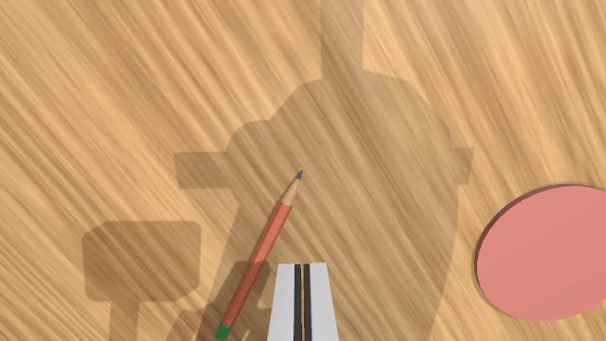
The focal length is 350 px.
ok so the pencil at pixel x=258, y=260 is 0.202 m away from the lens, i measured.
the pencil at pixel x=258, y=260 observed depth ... 0.202 m
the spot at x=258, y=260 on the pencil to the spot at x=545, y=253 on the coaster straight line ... 0.167 m
